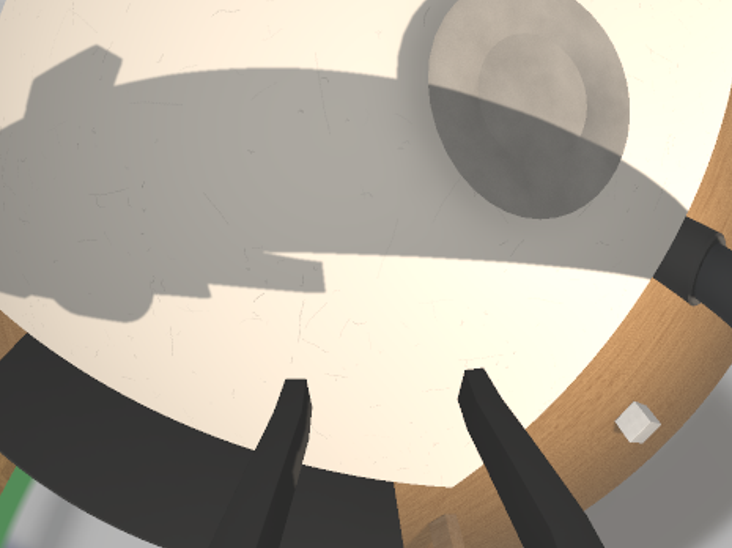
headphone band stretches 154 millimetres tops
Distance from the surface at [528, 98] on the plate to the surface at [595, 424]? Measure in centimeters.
218.4

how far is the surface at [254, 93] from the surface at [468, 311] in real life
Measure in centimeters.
19

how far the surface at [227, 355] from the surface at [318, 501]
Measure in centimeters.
31.8

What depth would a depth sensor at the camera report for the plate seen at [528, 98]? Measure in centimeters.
14.7

